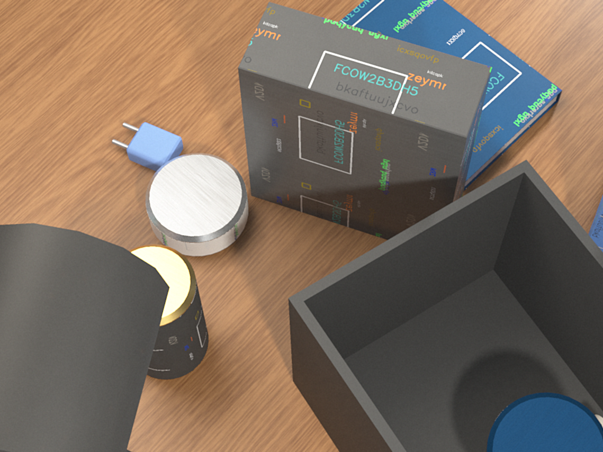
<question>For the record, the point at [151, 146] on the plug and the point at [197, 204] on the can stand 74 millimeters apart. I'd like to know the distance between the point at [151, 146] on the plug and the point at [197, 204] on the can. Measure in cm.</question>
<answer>7.4 centimeters</answer>
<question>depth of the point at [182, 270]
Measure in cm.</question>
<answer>~81 centimeters</answer>
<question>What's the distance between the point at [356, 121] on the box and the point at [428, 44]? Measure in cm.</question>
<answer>~22.9 centimeters</answer>
